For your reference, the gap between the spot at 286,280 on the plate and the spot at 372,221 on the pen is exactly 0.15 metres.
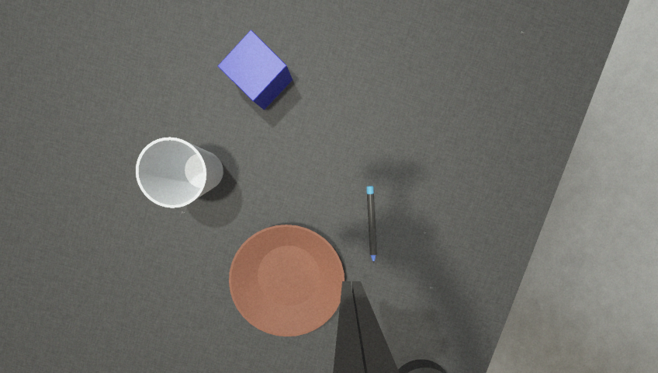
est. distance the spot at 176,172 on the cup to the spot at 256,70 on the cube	0.172 metres
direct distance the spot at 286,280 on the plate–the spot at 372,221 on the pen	0.15 metres
